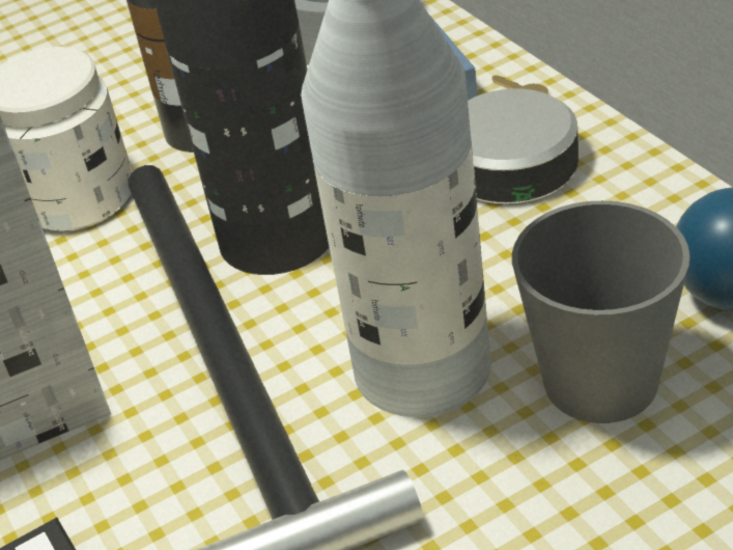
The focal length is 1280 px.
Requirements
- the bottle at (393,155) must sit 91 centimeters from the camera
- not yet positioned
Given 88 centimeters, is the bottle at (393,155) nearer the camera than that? yep
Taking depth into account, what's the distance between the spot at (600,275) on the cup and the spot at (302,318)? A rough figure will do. 18 centimeters
